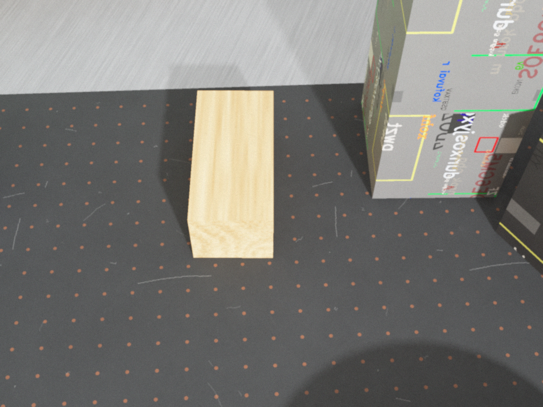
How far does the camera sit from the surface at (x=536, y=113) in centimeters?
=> 45.5
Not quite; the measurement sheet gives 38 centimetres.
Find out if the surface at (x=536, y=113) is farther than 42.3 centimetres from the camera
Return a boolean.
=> False
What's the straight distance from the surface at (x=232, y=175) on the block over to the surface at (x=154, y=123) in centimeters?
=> 7.7
